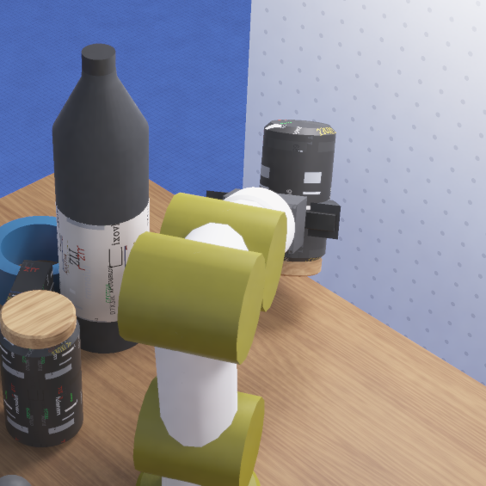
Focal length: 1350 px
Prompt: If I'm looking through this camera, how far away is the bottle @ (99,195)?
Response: 121.9 cm

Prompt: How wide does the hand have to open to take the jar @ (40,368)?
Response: 7 cm

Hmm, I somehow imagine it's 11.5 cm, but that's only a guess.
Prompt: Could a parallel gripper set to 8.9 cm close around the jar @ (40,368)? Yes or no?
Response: yes

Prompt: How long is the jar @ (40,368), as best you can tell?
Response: 14.3 cm

